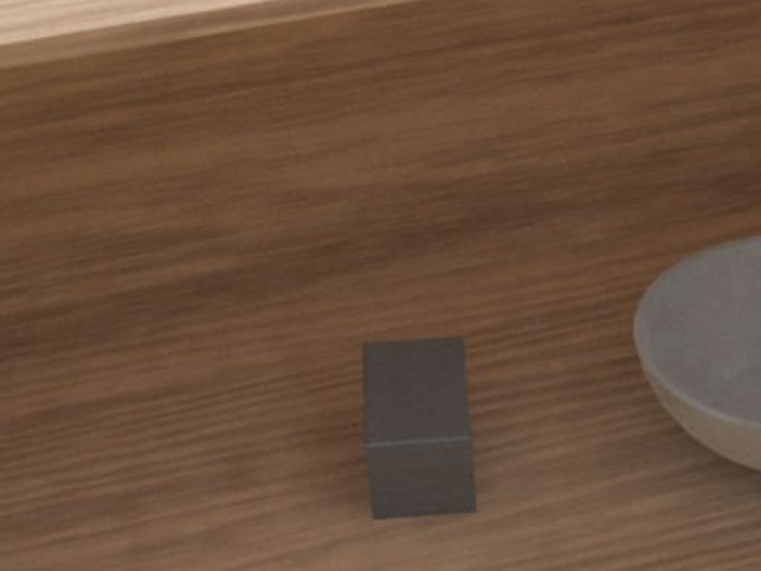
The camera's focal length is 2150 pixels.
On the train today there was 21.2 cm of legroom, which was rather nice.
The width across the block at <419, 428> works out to 3.3 cm.
